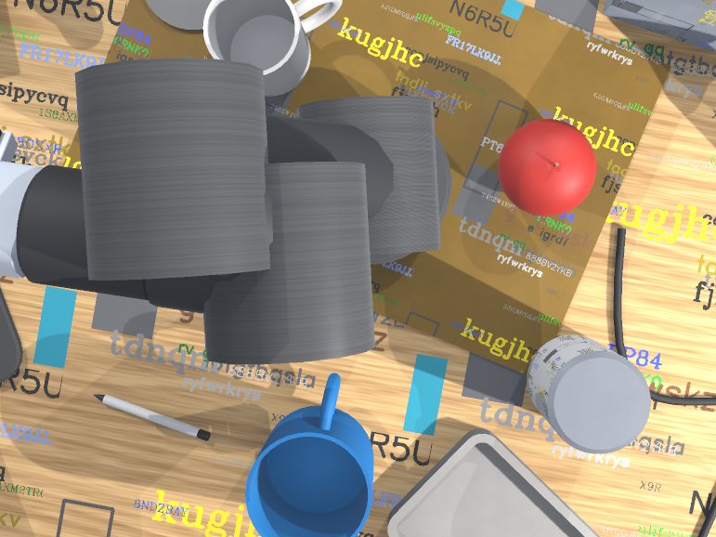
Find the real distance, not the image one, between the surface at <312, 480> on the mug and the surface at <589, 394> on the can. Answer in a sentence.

In the real scene, the surface at <312, 480> on the mug and the surface at <589, 394> on the can are separated by 24.9 cm, point to point.

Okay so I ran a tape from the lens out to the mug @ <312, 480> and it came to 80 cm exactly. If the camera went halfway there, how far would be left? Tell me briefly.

That comes to 40 cm.

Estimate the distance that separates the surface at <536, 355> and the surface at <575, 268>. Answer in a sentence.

From the surface at <536, 355> to the surface at <575, 268> it is 7.8 cm.

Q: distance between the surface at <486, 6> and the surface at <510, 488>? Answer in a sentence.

The Euclidean distance from the surface at <486, 6> to the surface at <510, 488> measures 39.5 cm.

